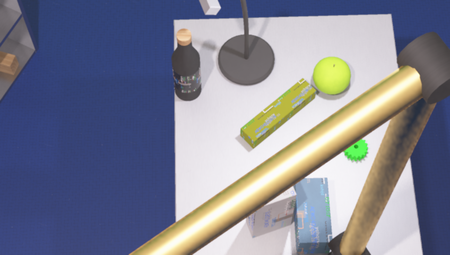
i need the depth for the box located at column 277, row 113 6.4 ft
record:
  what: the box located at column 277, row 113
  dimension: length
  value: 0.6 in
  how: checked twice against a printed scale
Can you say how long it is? I think there's been a mix-up: it looks like 0.6 ft, not 0.6 in.
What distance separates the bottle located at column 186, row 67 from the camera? 6.2 ft
